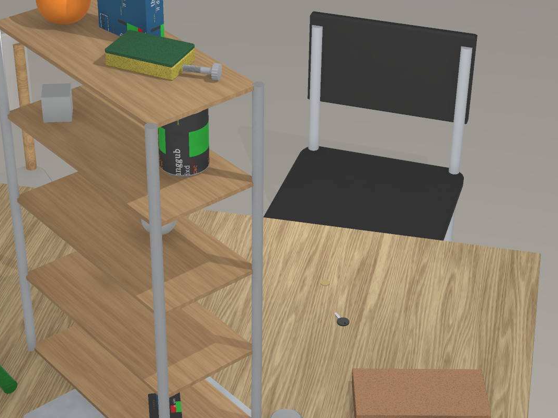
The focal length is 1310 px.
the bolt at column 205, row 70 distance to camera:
1.83 m
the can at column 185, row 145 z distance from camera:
1.88 m
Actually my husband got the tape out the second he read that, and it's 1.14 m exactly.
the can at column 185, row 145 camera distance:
1.14 m
